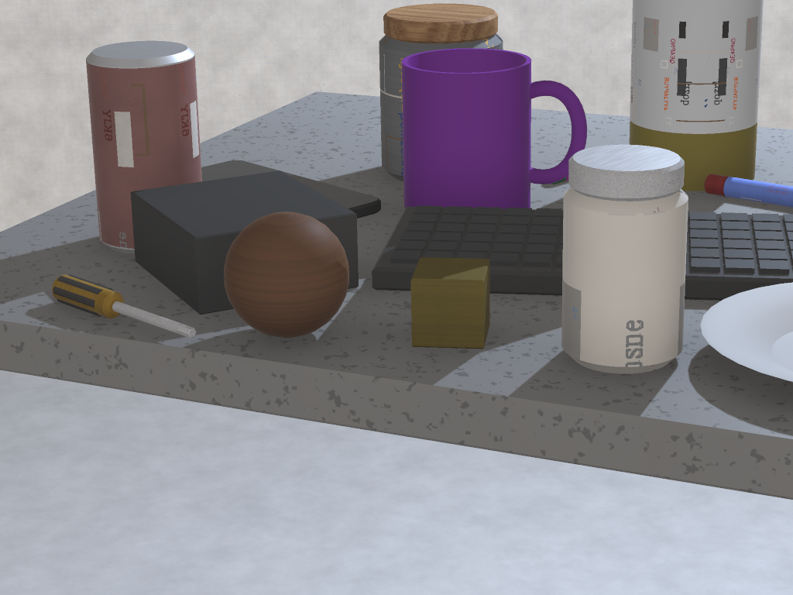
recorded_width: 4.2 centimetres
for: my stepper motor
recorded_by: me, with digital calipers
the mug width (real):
11.8 centimetres
